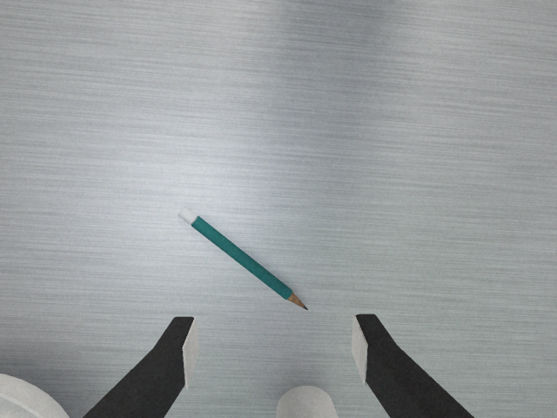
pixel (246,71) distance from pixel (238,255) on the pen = 12.9 cm
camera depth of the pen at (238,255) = 26.4 cm
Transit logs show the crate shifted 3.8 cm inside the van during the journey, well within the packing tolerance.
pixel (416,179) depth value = 26.6 cm
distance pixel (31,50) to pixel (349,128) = 21.6 cm
